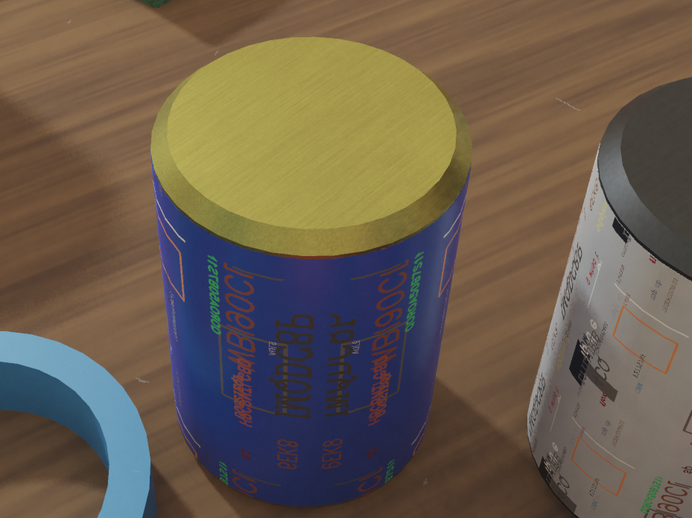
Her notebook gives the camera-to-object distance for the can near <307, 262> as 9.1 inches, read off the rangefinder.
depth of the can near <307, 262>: 9.1 inches
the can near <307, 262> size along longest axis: 4.6 inches
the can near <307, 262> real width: 2.6 inches
